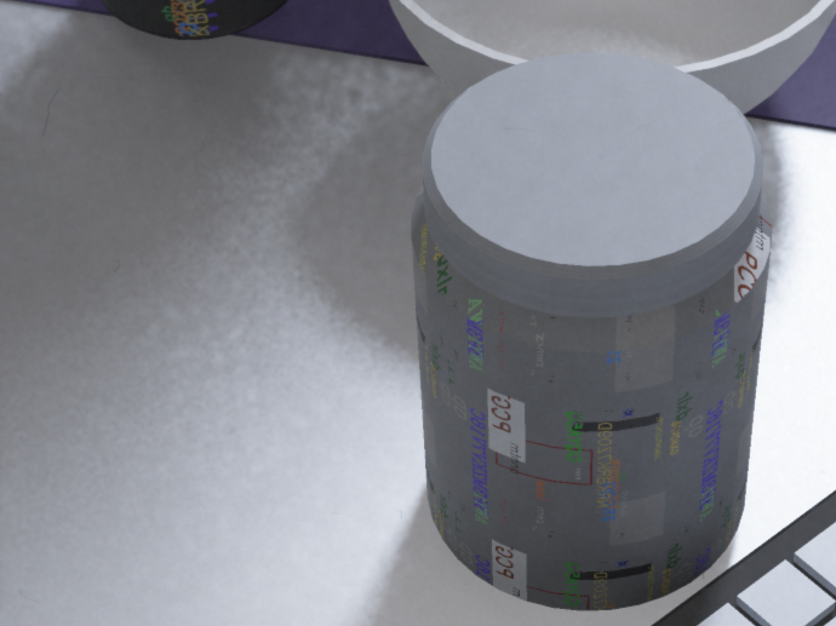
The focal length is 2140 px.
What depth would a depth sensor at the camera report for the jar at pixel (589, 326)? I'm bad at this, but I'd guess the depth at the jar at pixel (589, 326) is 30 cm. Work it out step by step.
Physical span ≈ 7.6 cm
Edges: (417, 331), (761, 331)
Span in pixels = 761 - 417 = 344 px
Distance = focal length · physical span / span in pixels = 2140 · 7.6 / 344 = 47.3 cm
